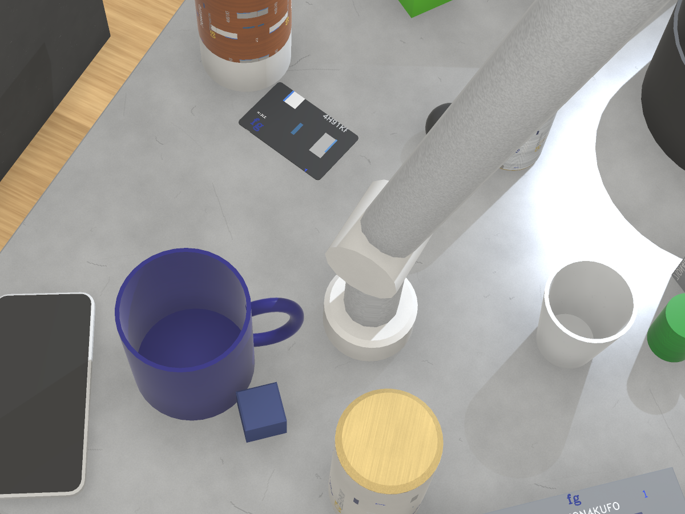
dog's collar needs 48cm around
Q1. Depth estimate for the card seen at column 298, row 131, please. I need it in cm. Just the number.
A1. 90

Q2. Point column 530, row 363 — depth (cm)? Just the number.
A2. 82

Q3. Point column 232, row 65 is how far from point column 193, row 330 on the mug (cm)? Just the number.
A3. 22

